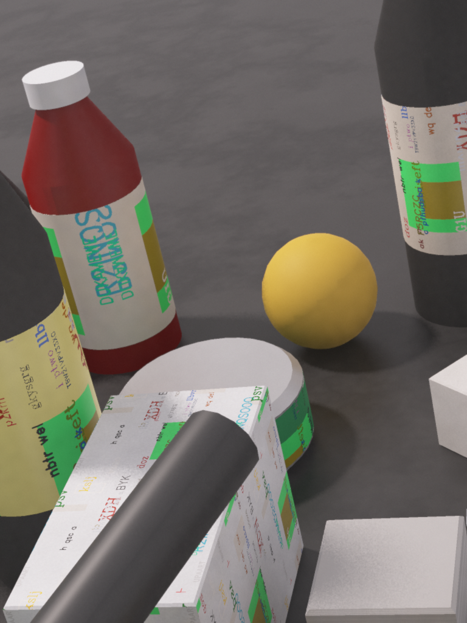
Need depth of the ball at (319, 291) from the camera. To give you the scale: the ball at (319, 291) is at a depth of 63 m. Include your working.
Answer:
63 m can't be right, so I'll go by the picture.
Real span ~ 5.5 cm
Endpoints: (275, 327), (363, 254)
Span in pixels = sqrt((363 - 275)**2 + (327 - 254)**2) = 114 px
Focal length ~ 1300 px
Depth = focal length * real span / span in pixels = 1300 * 5.5 / 114 = 62.7 cm
